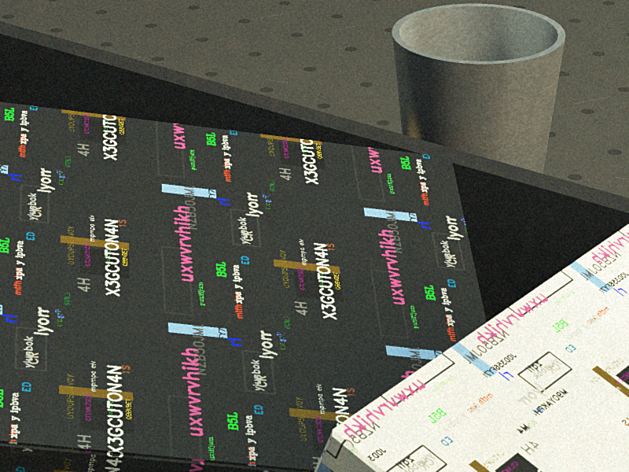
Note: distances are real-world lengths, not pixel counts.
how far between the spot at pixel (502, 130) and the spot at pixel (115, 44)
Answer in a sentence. My estimate is 13.2 in.
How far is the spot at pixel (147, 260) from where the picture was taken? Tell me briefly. Looks like 27.1 in.
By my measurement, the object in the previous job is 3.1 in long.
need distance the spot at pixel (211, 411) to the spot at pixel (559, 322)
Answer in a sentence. They're about 6.5 in apart.
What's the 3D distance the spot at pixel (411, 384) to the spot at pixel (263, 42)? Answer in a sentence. It comes to 27.2 in.
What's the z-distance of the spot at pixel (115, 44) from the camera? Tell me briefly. Roughly 45.1 in.
